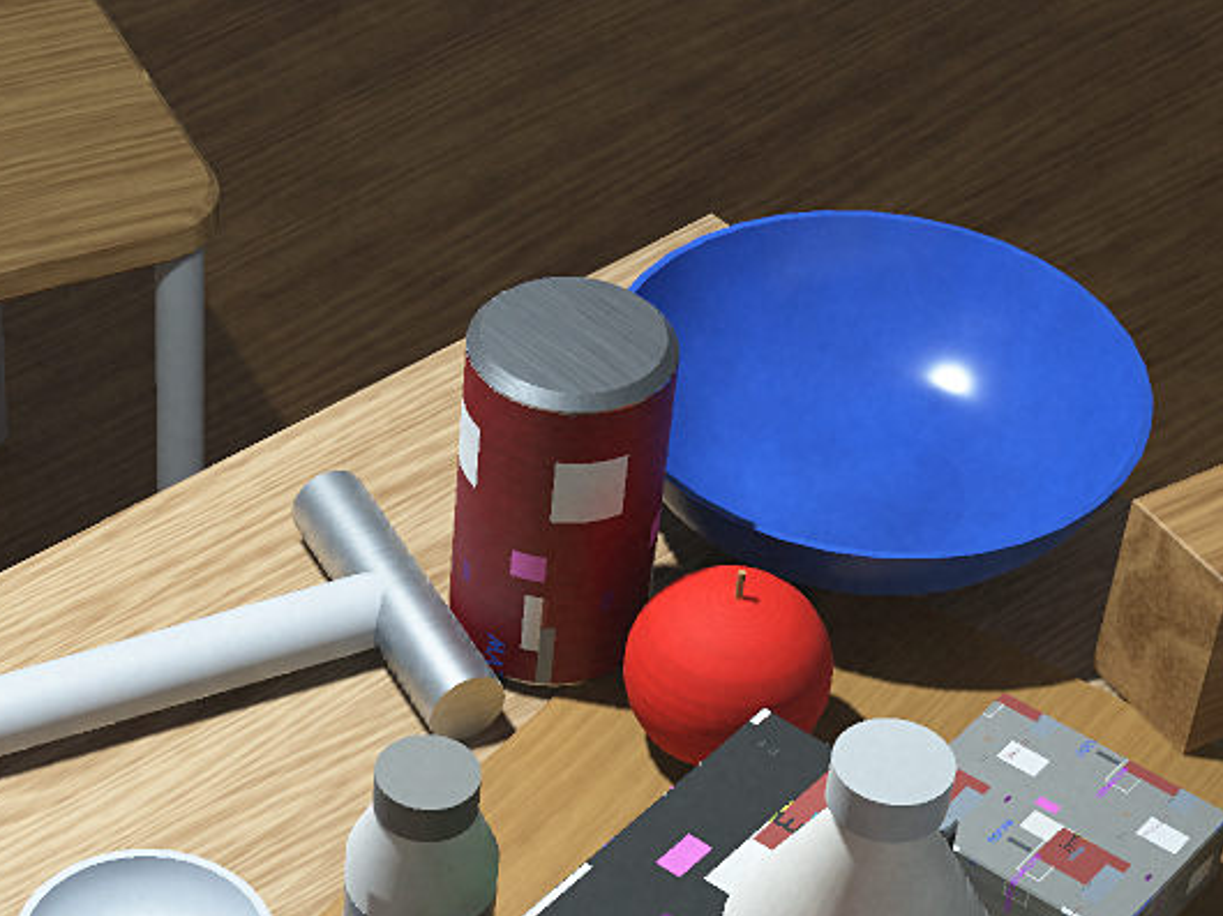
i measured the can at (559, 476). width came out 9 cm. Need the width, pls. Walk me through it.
Actual size = 9.0 cm (from the question)
Answer: 9.0 cm
